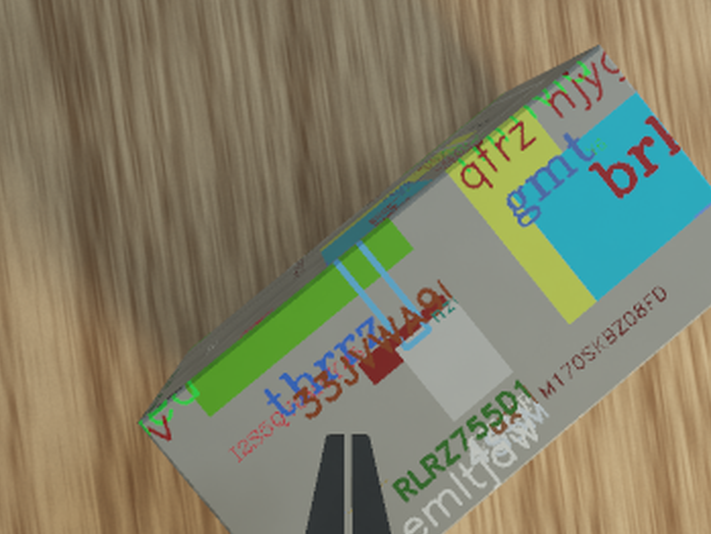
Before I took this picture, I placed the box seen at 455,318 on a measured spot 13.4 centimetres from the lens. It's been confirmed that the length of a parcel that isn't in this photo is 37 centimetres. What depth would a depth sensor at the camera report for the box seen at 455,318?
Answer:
13.4 centimetres.
